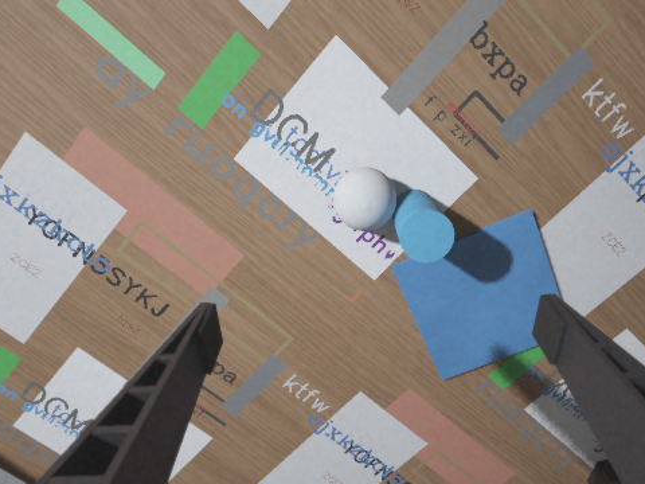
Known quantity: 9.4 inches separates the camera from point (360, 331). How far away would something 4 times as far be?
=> 37.6 inches
